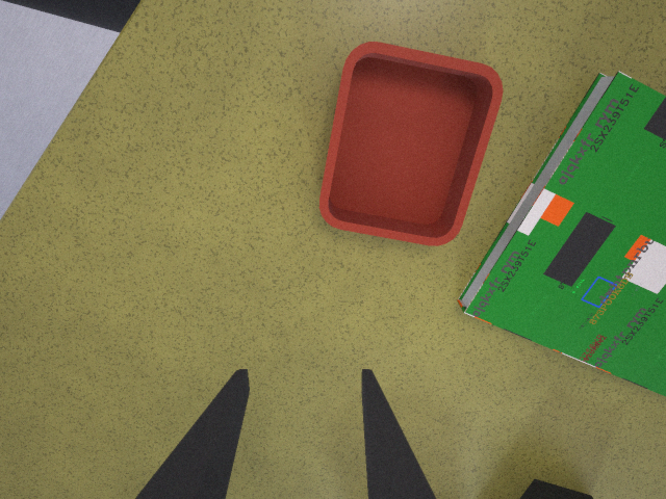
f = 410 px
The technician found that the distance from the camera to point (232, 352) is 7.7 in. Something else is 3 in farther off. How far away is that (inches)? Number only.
10.7
